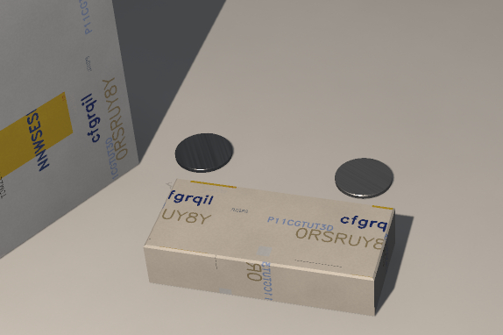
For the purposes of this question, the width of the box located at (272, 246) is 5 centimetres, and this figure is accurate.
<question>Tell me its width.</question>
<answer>5 centimetres</answer>
